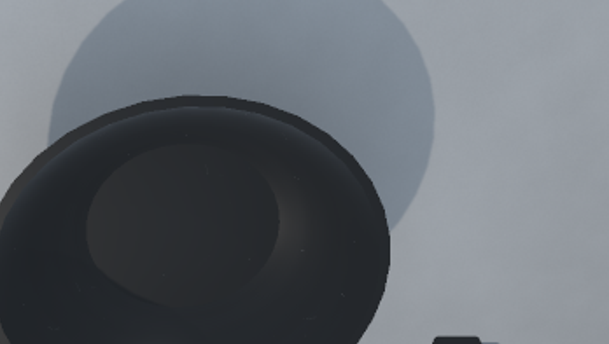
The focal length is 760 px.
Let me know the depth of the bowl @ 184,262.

23.9 cm.

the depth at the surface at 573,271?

28.3 cm.

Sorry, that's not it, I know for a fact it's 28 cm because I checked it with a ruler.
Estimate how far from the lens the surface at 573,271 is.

28 cm.

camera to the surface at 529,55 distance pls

23.3 cm.

